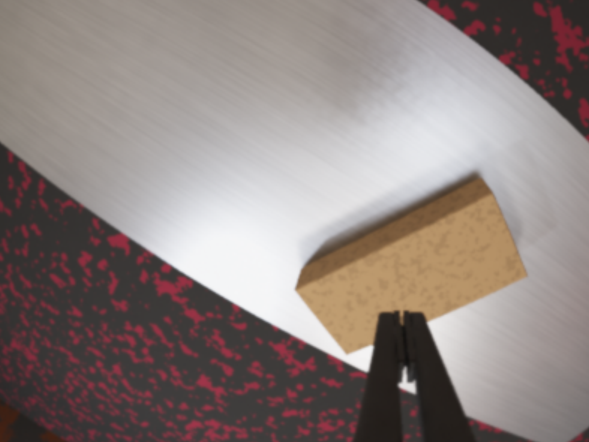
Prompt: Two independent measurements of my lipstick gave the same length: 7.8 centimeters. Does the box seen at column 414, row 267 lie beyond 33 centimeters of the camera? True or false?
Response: False

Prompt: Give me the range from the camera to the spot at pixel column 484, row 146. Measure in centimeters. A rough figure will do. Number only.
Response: 21

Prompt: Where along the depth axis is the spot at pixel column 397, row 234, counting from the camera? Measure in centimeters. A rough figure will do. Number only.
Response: 22

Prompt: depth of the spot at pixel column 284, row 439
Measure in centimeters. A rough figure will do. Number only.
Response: 36

